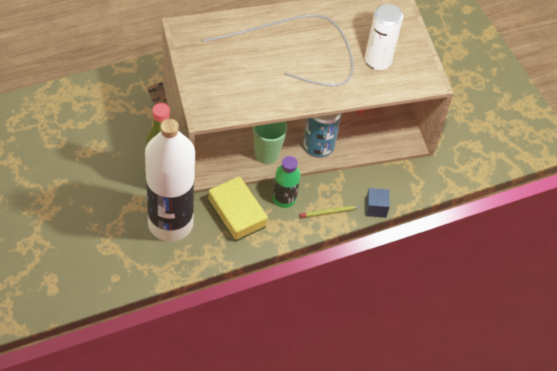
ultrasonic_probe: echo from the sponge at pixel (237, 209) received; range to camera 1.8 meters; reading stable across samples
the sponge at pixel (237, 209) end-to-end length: 0.1 meters
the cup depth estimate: 1.8 meters
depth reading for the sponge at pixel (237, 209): 1.8 meters
